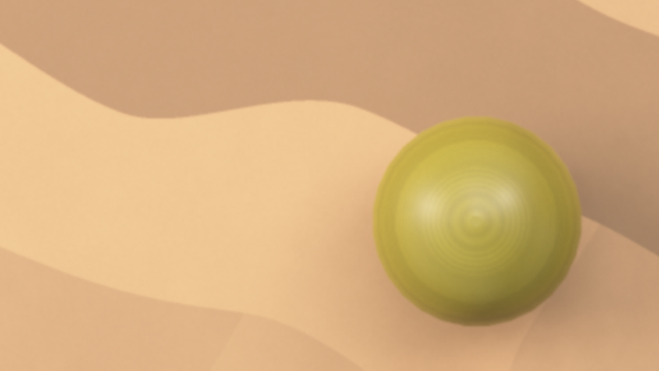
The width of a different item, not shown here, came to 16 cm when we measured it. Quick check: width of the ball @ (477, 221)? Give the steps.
Distance from the camera ≈ 47.9 cm
Edge pixels: (372, 221), (580, 221)
Apparent span = 580 − 372 = 208 px
Focal length ≈ 2830 px
Real span = distance from the camera × apparent span ÷ focal length = 47.9 × 208 ÷ 2830 = 3.5 cm
